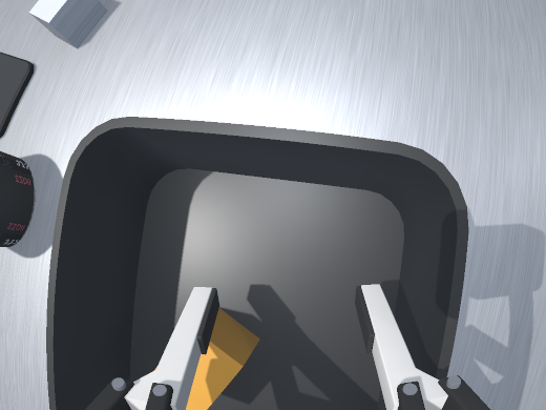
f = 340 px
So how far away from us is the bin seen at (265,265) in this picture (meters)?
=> 0.187 m
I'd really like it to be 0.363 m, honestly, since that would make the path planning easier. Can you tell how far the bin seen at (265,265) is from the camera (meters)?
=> 0.187 m
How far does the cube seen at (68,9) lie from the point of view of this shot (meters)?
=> 0.199 m
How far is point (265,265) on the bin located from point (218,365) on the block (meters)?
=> 0.066 m
